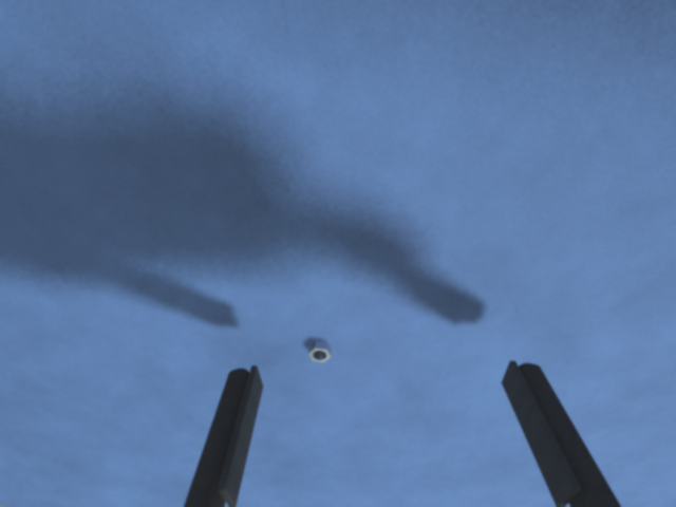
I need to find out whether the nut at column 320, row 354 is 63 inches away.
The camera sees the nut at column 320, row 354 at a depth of 6.4 inches.
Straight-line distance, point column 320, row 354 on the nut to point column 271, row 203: 3.2 inches.
